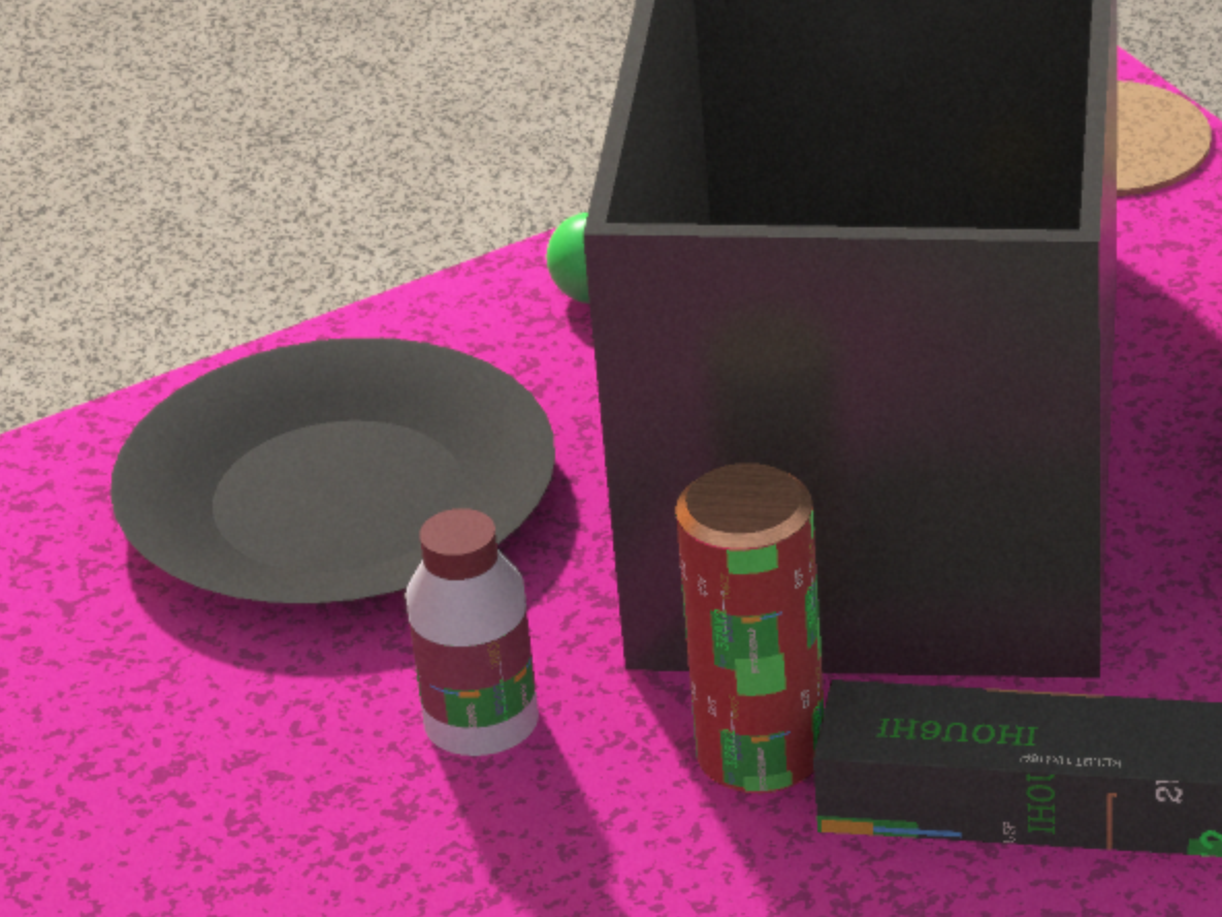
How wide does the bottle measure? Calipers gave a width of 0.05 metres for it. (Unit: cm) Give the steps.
True span = 5.0 cm (given)
Answer: 5.0 cm
